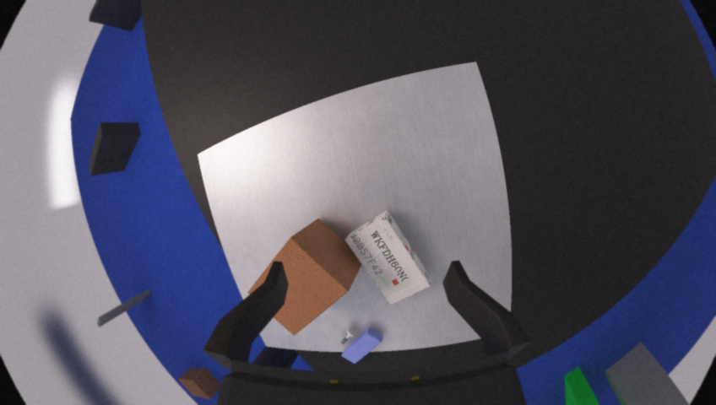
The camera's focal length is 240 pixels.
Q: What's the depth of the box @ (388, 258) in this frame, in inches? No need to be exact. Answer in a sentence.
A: The range from the camera to the box @ (388, 258) is 10 in.
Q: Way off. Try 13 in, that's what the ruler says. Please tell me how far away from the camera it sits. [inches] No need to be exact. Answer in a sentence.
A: The depth of the box @ (388, 258) is 13 in.
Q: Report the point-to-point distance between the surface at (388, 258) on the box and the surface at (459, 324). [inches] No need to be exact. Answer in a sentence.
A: As the crow flies, the surface at (388, 258) on the box to the surface at (459, 324) is 8 in.
